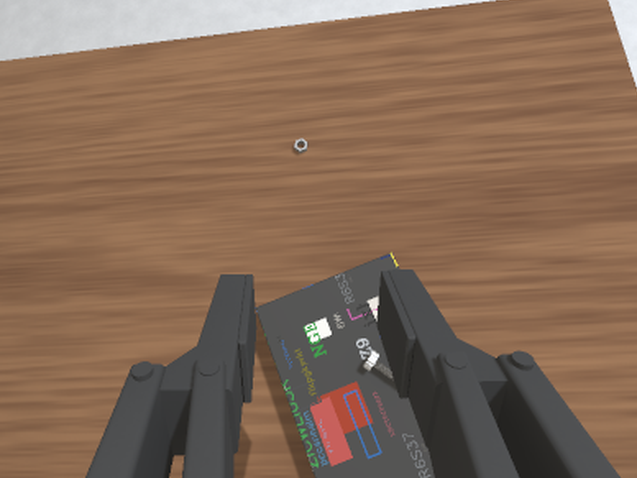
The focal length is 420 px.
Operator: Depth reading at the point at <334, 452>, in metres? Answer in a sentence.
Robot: It's roughly 0.268 m from the lens.
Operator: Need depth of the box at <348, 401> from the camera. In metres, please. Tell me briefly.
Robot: 0.274 m, roughly.
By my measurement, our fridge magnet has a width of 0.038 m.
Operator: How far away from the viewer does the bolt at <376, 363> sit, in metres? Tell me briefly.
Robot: 0.271 m from the camera.
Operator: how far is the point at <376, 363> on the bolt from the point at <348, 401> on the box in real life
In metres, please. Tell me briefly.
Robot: 0.03 m
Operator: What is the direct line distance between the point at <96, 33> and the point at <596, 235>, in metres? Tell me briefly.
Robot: ~1.394 m
